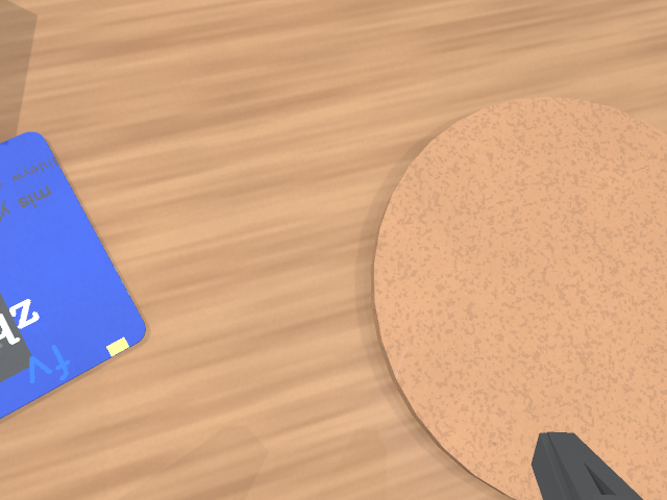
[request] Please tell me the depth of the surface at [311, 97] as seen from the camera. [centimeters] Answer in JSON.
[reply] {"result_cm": 14}
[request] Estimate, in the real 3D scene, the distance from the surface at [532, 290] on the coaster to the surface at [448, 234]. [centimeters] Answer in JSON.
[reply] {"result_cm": 2}
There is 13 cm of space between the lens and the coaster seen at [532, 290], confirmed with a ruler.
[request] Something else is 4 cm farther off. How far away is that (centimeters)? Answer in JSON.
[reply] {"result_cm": 17}
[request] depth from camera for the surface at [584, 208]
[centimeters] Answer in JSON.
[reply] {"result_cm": 14}
